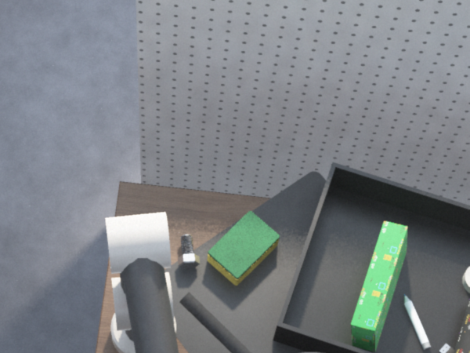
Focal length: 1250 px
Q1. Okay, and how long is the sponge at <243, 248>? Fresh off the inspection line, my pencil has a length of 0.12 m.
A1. About 0.11 m

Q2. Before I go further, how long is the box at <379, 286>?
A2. About 0.2 m

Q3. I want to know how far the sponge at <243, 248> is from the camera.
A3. About 2.03 m

